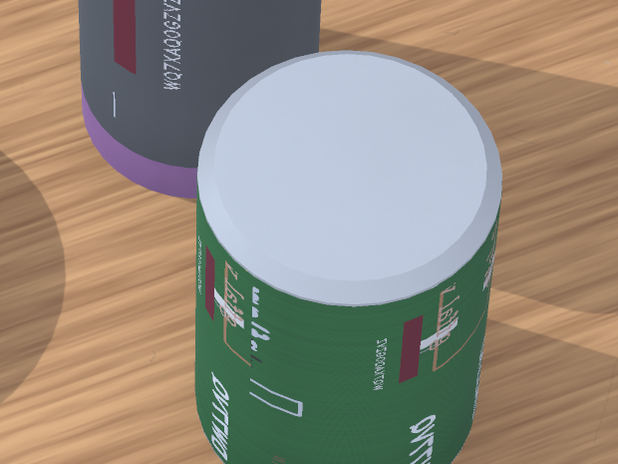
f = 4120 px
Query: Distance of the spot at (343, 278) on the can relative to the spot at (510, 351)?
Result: about 0.129m
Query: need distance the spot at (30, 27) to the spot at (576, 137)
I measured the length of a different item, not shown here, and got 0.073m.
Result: about 0.155m
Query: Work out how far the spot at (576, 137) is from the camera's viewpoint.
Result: about 1.133m
